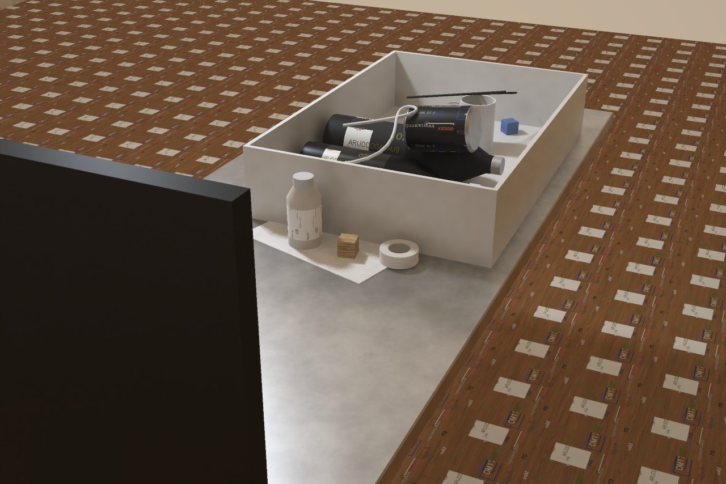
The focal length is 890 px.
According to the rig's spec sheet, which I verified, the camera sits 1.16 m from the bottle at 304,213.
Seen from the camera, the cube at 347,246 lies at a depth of 1.16 m.
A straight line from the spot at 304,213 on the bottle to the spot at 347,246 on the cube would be 0.07 m long.
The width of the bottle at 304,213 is 0.04 m.
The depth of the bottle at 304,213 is 1.16 m.
